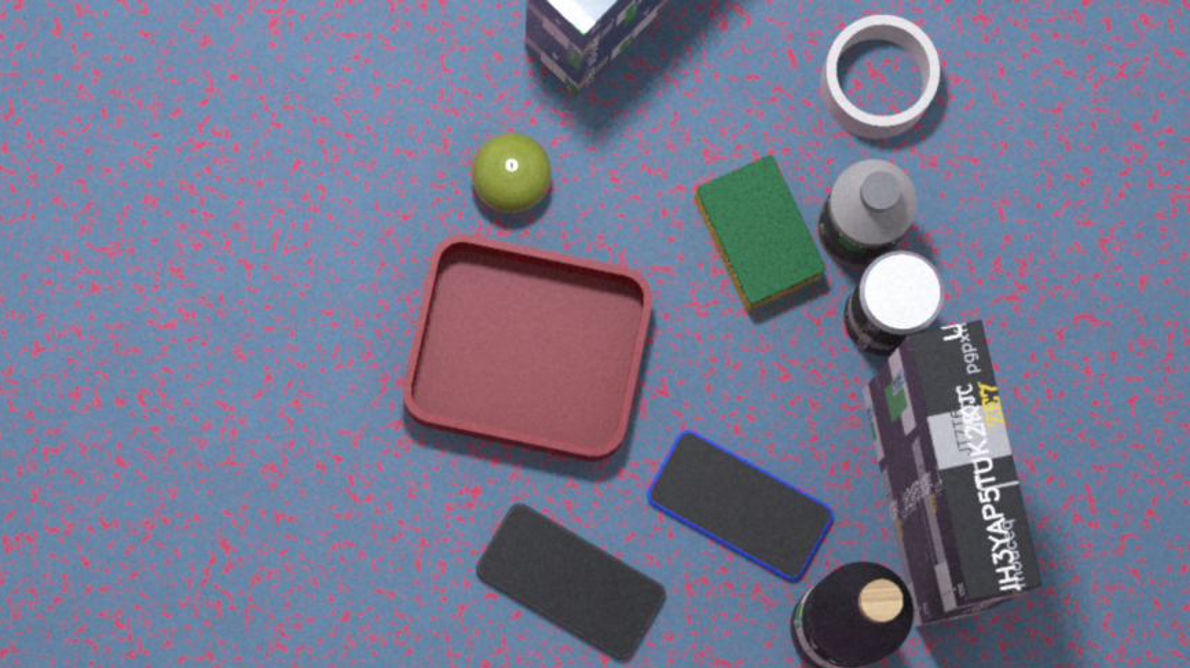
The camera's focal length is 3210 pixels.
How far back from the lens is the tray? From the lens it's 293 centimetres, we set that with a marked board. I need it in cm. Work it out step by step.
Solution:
Distance ≈ 293.0 cm (your figure)
There's nothing to calculate: the depth is 293.0 cm.
